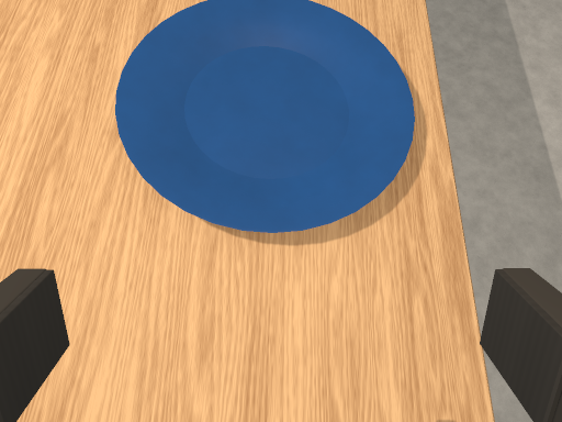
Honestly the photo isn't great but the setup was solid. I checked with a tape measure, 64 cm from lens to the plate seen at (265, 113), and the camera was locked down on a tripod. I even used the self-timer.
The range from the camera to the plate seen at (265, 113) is 64 cm.
